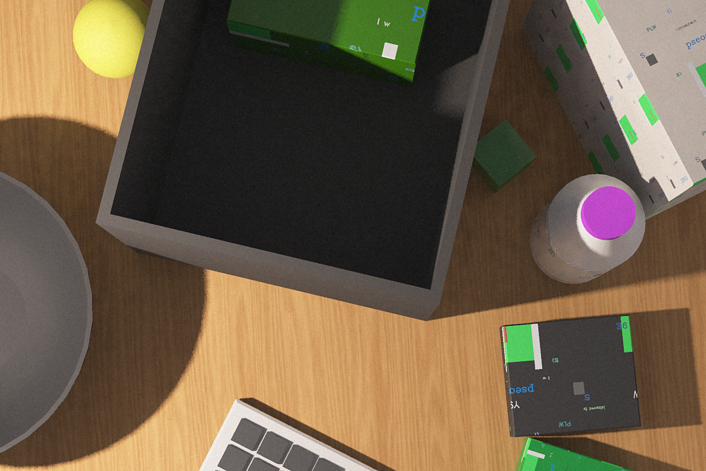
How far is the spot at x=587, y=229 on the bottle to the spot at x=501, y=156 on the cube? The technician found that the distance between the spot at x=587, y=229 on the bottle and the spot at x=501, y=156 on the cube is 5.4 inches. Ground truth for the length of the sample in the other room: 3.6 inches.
5.4 inches
